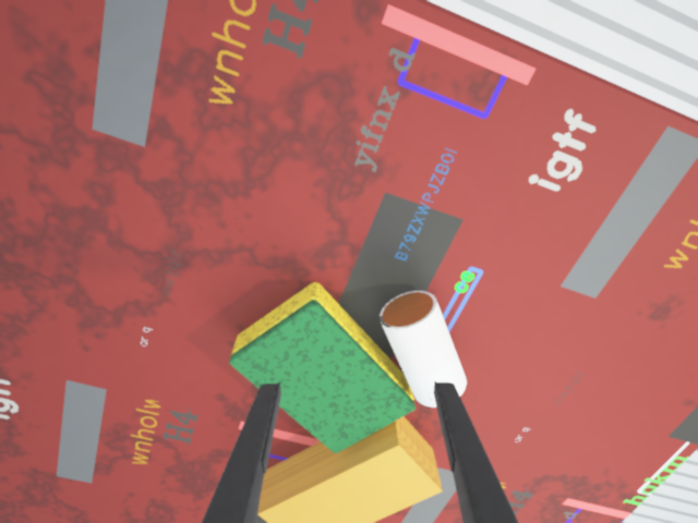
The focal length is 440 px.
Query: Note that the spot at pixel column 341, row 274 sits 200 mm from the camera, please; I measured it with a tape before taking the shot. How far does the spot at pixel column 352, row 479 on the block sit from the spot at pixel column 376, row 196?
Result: 145 mm.
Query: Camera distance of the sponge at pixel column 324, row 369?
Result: 199 mm.
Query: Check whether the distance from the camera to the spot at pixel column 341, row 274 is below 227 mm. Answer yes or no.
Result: Yes.
